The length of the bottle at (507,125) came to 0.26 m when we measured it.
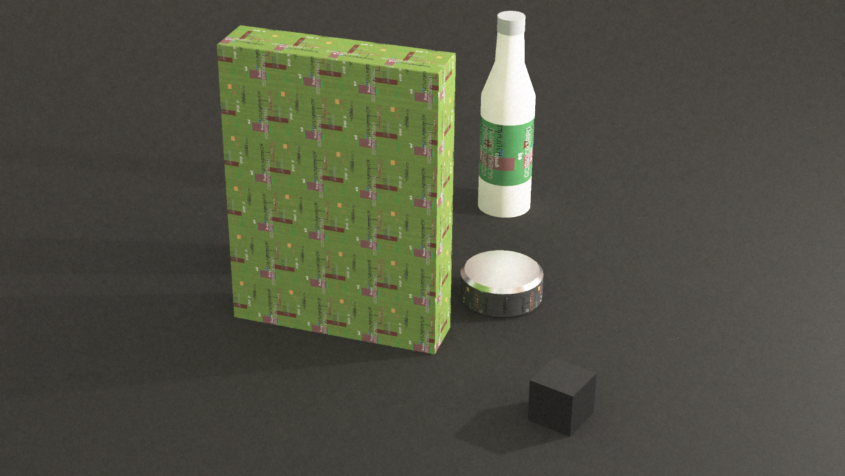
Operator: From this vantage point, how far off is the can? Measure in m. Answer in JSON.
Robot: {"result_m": 1.62}
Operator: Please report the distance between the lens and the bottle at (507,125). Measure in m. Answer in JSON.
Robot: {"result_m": 1.78}
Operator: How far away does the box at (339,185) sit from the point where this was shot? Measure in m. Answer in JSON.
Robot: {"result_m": 1.5}
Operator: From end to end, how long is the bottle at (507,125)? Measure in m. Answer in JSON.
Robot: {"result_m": 0.26}
